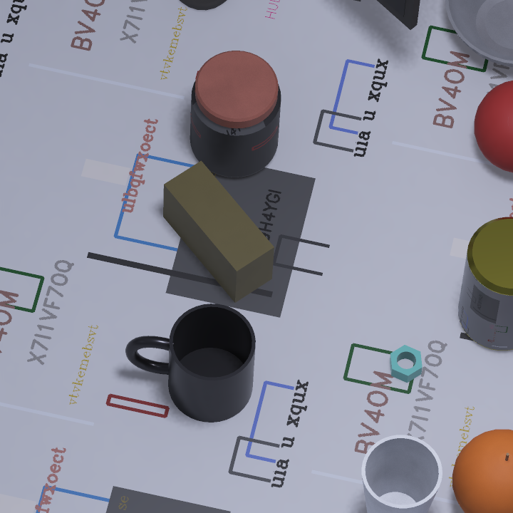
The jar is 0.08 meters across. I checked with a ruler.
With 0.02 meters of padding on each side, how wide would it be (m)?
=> 0.12
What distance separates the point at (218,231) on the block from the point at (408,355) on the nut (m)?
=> 0.2
